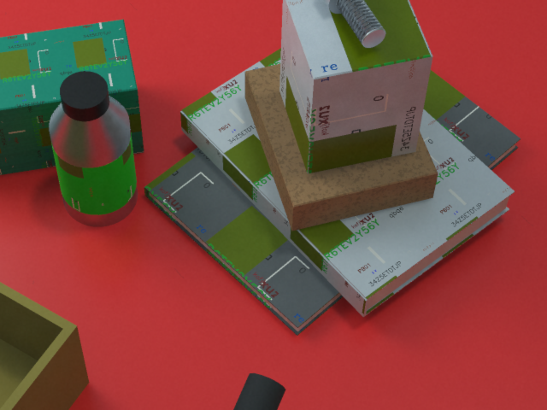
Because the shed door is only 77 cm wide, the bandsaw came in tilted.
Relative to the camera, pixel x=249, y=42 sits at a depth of 101.3 cm.
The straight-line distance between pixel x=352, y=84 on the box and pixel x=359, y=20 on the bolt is 3.8 cm.
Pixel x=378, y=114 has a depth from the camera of 83.4 cm.
